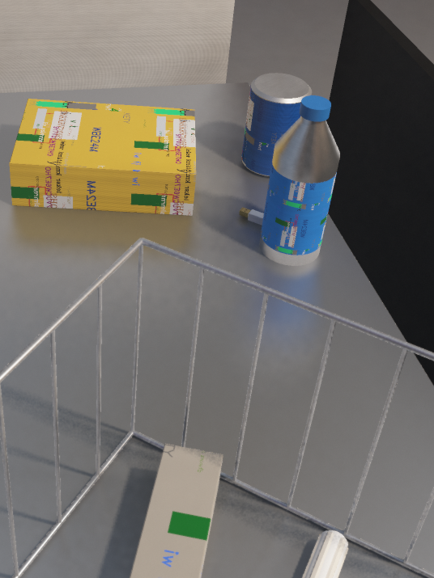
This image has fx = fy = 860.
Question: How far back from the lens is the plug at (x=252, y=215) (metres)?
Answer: The camera sees the plug at (x=252, y=215) at a depth of 0.998 m.

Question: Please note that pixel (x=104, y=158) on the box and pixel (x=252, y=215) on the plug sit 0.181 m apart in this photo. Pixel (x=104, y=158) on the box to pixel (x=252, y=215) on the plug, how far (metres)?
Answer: A straight line from pixel (x=104, y=158) on the box to pixel (x=252, y=215) on the plug would be 0.181 m long.

